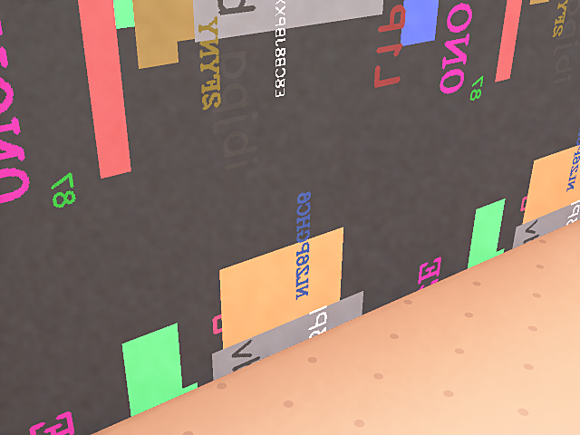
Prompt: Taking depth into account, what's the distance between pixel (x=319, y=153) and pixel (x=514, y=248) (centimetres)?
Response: Around 11.2 cm, point to point.

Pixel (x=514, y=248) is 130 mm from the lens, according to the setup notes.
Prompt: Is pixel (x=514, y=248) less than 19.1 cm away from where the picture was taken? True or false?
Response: True.

